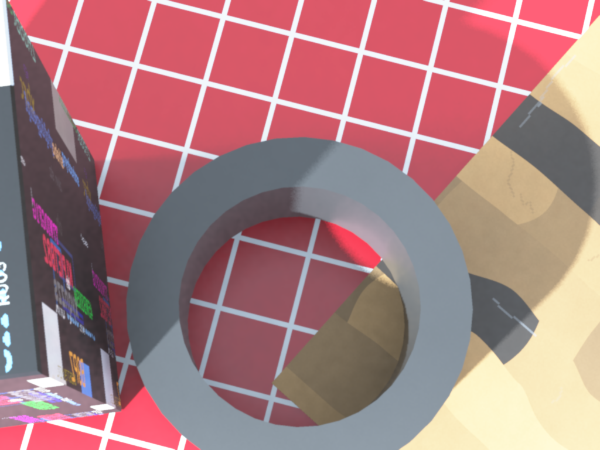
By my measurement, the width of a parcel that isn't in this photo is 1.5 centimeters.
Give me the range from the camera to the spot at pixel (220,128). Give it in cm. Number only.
46.5

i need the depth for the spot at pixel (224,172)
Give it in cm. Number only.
41.2

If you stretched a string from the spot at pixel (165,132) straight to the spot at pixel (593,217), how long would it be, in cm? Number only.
15.7

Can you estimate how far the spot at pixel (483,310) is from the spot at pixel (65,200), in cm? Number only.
16.3

